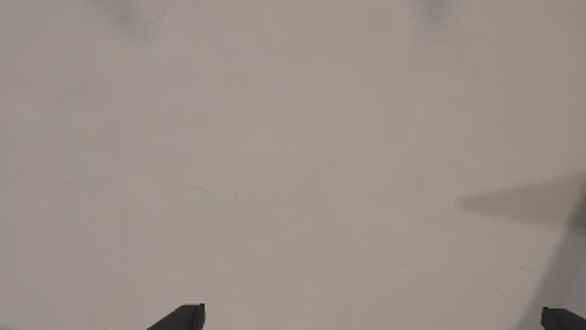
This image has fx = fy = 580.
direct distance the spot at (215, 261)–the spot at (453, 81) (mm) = 97
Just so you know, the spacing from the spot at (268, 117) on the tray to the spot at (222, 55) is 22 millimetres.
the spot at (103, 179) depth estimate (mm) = 175
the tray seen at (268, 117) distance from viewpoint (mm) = 167
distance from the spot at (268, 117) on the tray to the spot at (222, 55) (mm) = 22
